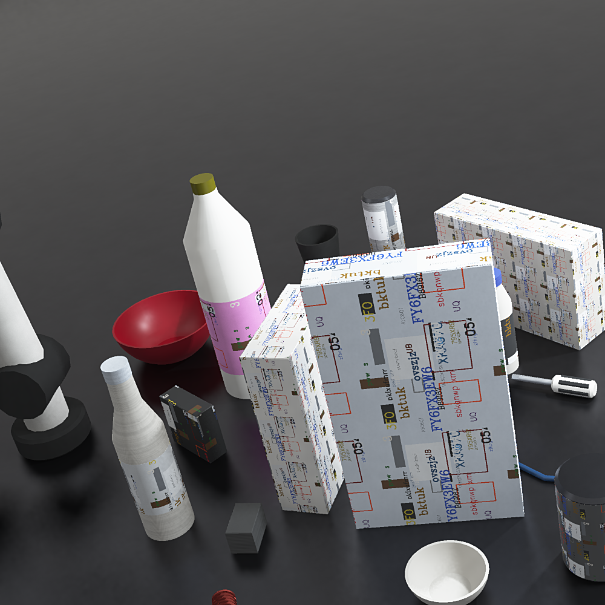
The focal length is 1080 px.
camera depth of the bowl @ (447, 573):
111.5 centimetres
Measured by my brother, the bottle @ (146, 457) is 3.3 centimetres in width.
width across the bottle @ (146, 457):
3.3 centimetres
